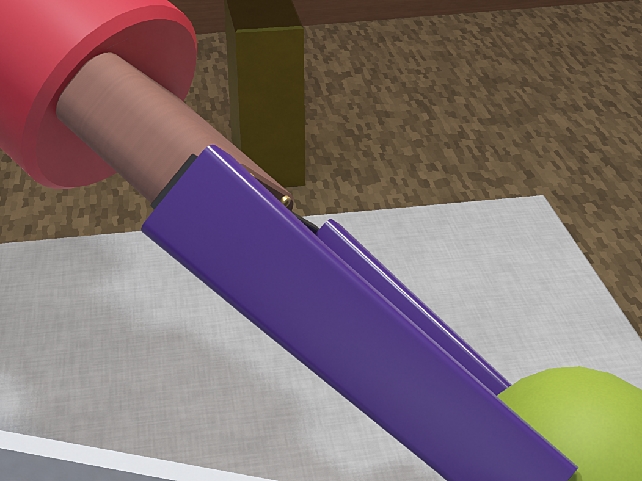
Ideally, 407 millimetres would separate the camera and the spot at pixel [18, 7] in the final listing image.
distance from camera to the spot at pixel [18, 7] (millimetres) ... 327
